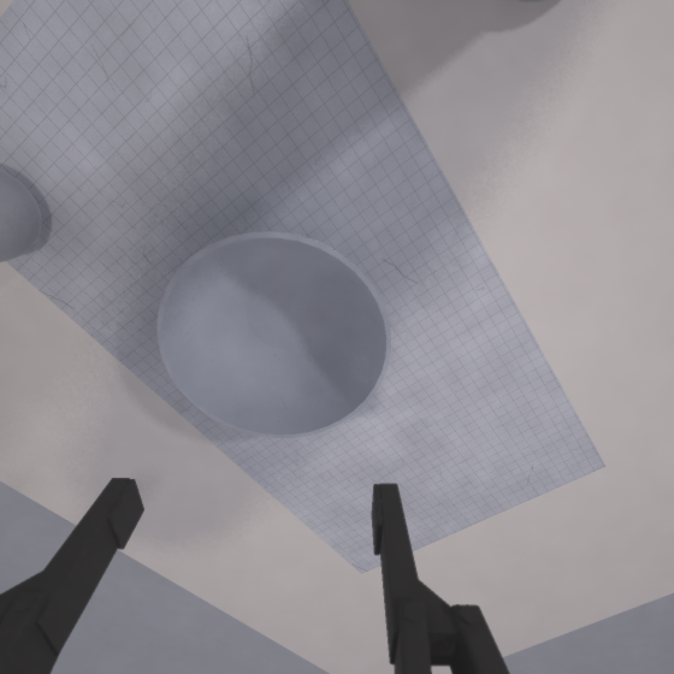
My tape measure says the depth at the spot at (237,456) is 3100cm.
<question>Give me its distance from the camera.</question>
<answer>3100cm can't be right. It looks like about 35.3cm.</answer>
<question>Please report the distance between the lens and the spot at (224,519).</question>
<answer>39.3cm</answer>
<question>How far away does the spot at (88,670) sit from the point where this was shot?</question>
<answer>204.9cm</answer>
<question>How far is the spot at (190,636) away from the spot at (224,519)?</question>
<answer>205.5cm</answer>
